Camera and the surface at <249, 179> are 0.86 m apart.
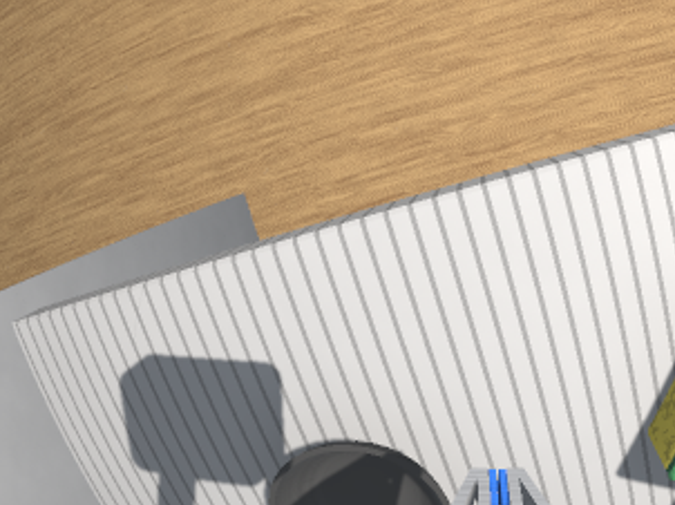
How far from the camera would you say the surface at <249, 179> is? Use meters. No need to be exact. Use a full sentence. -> The distance from the camera to the surface at <249, 179> is 0.86 m.
